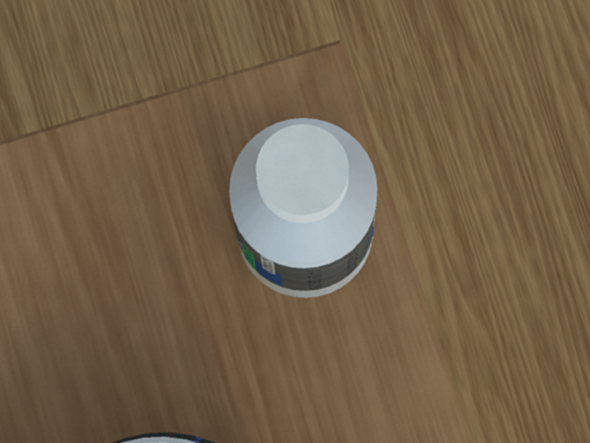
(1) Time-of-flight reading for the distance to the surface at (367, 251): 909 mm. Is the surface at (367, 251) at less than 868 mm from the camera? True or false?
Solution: False
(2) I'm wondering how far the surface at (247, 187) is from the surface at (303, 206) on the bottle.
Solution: Approx. 34 mm
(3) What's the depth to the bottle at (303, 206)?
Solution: Approx. 811 mm
